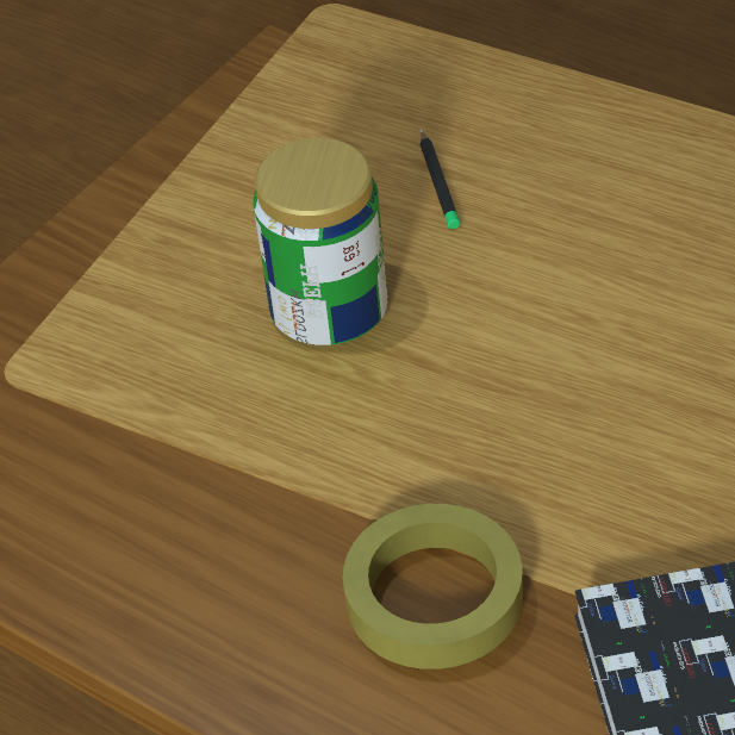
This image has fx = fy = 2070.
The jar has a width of 79 mm.
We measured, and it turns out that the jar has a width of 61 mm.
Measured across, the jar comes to 61 mm.
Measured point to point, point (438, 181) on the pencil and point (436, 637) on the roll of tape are 319 mm apart.
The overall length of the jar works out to 104 mm.
